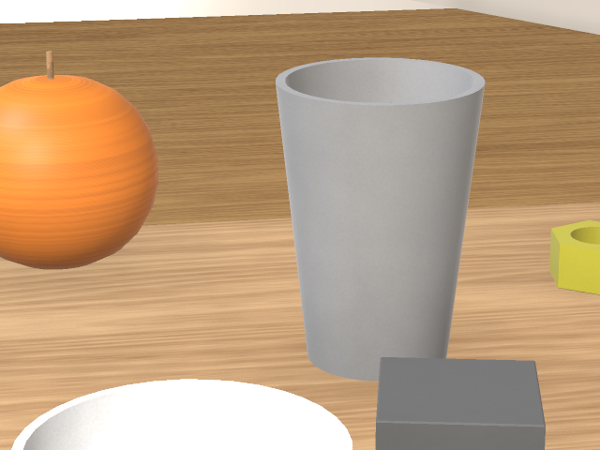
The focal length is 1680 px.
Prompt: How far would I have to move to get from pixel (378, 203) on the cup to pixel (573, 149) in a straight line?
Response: Estimated: 2.931 meters.

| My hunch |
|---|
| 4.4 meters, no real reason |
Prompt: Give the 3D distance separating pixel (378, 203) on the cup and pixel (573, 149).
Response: Roughly 2.931 meters in a straight line.

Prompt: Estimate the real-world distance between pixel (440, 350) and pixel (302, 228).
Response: 0.061 meters

